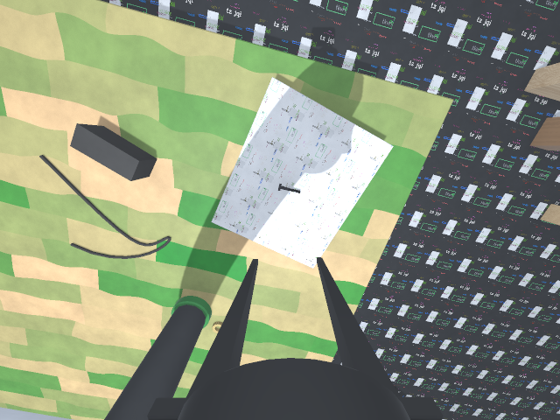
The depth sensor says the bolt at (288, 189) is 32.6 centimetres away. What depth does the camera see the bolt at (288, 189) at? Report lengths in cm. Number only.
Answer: 32.6
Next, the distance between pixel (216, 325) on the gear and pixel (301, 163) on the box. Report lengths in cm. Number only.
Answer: 43.7
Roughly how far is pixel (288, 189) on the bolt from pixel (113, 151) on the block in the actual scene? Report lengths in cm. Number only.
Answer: 28.9
